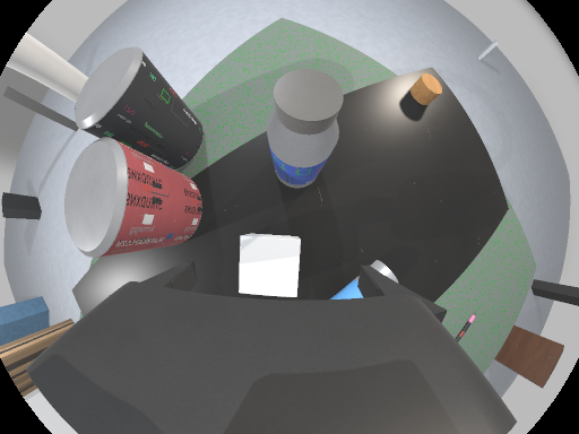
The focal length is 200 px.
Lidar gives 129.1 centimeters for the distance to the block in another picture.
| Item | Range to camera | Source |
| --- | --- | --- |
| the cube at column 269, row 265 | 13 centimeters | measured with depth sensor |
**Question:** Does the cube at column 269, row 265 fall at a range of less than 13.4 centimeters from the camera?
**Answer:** yep

